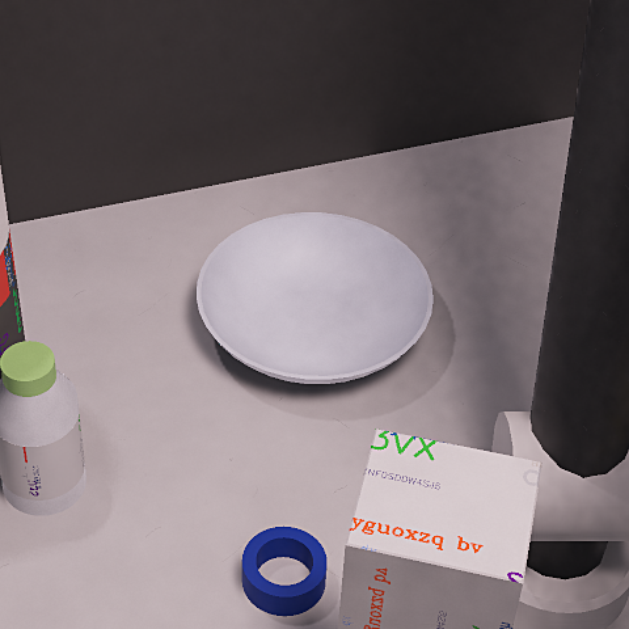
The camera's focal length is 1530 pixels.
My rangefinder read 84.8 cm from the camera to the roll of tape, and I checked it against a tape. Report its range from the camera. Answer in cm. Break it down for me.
Distance: about 84.8 cm (from the question)
There's nothing to calculate: the depth is 84.8 cm.
